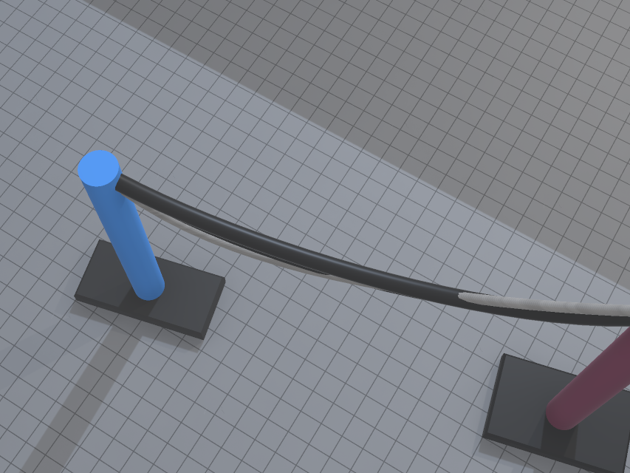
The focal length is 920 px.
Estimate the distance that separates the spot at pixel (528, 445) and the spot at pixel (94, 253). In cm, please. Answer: Roughly 39.7 cm in a straight line.
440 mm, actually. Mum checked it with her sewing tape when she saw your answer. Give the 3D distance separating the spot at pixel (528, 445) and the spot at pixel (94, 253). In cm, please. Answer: It comes to 44 cm.
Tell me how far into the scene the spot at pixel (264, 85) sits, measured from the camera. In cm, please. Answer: It's 98.2 cm away.
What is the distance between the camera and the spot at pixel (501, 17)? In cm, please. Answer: The depth is 102.1 cm.
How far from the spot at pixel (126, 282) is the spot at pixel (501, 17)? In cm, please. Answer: Straight line: 50.3 cm.
